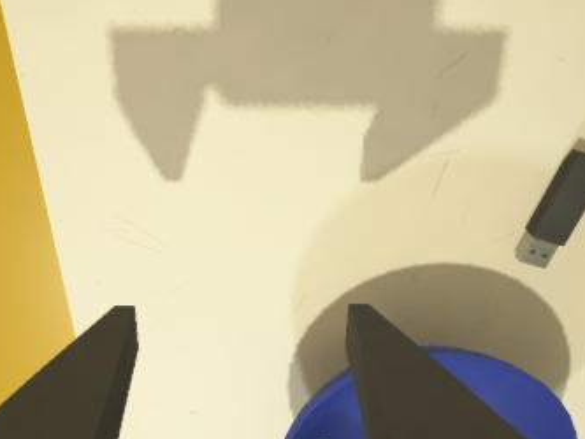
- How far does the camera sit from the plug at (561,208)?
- 23.5 cm
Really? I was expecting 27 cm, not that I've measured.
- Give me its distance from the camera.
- 23.5 cm
